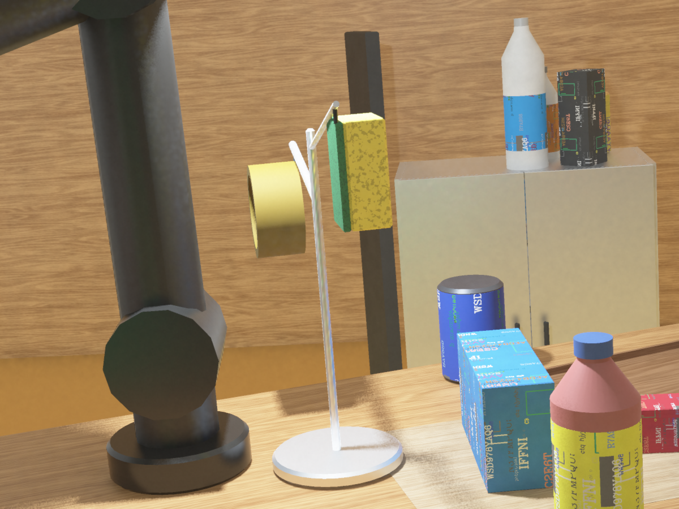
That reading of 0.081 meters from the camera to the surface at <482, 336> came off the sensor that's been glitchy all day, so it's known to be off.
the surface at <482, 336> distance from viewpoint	1.155 meters.
